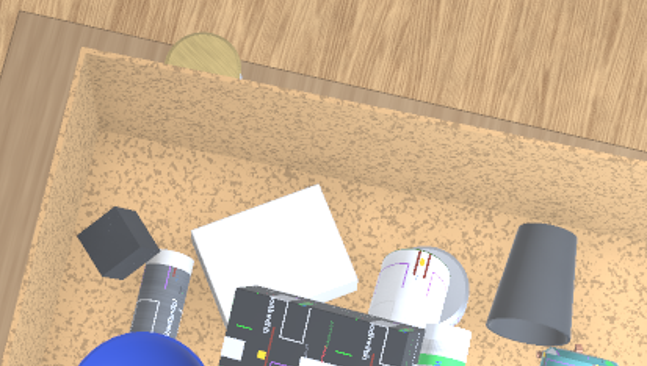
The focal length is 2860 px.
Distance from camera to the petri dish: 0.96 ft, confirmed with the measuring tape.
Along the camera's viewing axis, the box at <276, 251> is 9 ft out.
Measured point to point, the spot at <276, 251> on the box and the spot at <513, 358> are 0.8 ft apart.
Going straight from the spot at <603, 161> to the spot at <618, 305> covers 0.7 ft.
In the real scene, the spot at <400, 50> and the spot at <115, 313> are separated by 3.9 ft, point to point.
